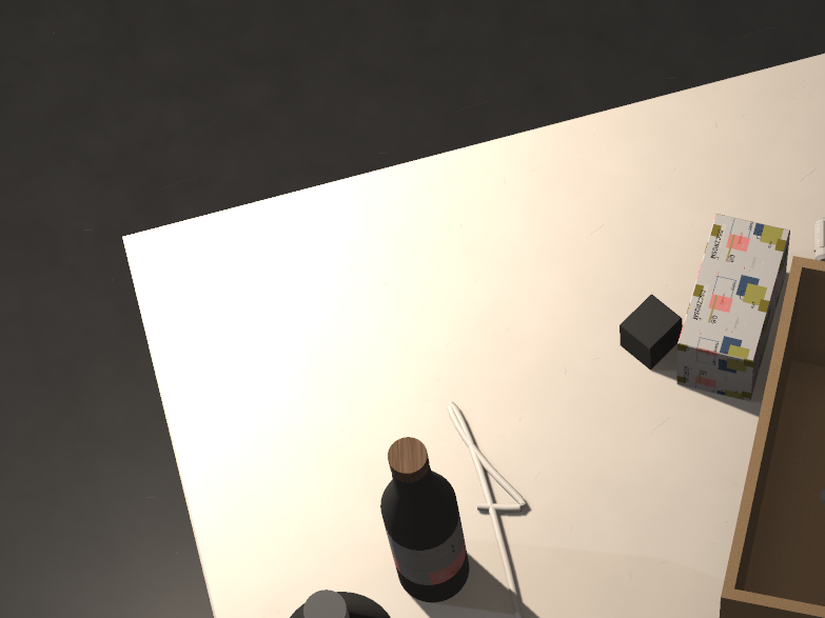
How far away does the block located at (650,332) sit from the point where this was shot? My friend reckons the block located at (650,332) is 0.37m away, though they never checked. ~2.06m
